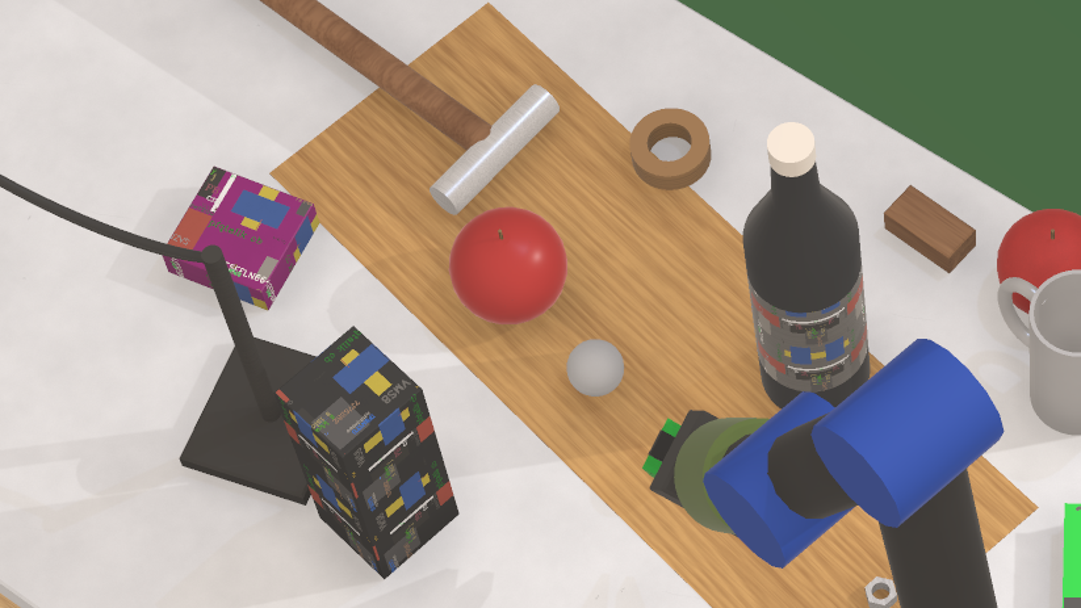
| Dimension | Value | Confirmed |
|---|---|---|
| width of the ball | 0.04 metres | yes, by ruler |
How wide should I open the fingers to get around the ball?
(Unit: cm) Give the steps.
Real span ≈ 4.0 cm (as stated)
No estimate is needed, so the answer is 4.0 cm.
